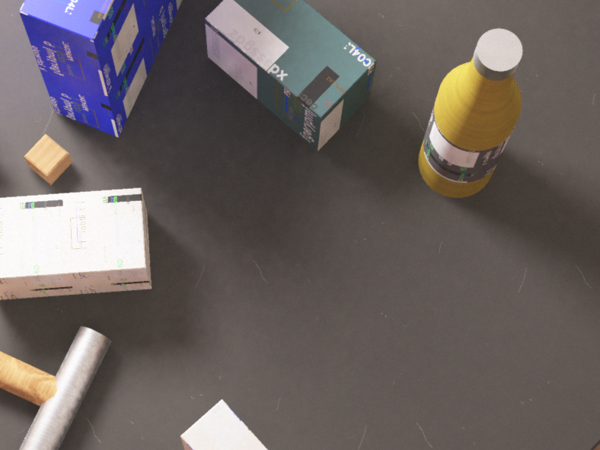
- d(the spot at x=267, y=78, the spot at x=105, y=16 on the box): 17 centimetres
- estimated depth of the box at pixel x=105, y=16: 105 centimetres
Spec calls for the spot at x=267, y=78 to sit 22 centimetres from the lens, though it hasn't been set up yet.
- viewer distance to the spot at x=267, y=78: 119 centimetres
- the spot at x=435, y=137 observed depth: 114 centimetres
